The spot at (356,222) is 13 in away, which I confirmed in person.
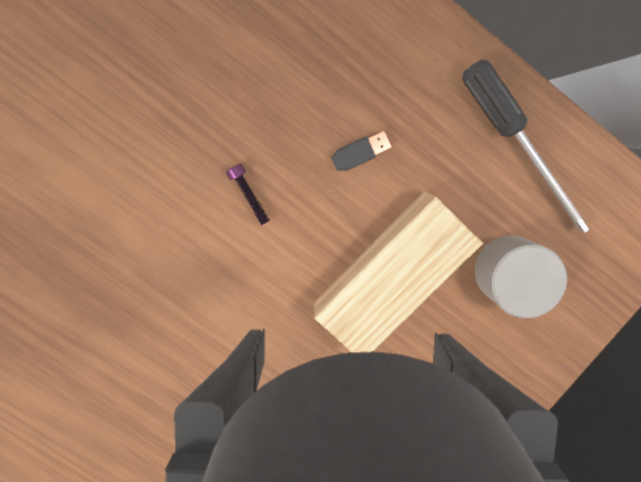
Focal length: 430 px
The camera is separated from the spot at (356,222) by 13 in.
